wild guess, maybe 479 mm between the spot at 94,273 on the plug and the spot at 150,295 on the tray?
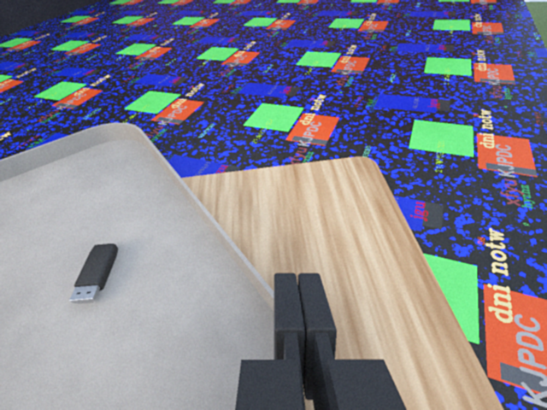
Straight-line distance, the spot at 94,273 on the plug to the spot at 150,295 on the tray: 39 mm.
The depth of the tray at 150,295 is 191 mm.
